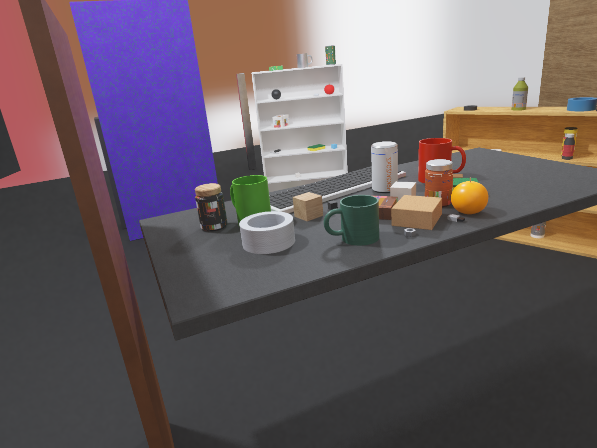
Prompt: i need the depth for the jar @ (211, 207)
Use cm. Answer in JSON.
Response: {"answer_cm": 91.8}

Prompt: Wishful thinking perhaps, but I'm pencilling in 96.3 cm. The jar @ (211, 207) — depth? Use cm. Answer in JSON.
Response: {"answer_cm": 91.8}

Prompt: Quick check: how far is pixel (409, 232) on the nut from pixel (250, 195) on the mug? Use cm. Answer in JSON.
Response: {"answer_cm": 34}

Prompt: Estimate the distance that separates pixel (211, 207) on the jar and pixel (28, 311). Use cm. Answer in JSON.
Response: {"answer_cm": 161.2}

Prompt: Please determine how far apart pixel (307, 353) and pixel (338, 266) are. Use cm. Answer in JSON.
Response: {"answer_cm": 89.9}

